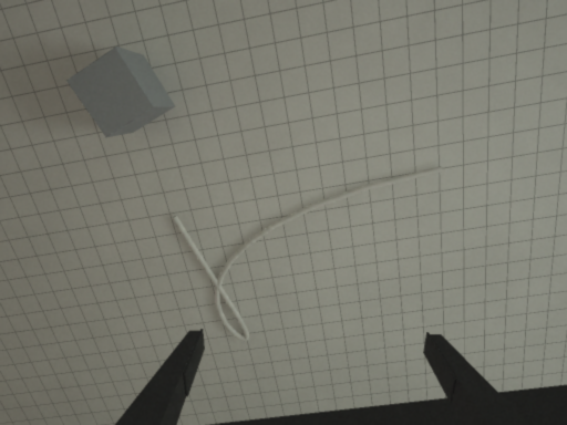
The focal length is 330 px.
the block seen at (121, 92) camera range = 8.6 in
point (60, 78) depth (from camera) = 10.1 in
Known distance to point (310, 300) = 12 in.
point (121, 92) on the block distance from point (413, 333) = 12.5 in
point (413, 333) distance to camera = 12.4 in
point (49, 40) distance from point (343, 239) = 10.8 in
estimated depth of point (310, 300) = 12 in
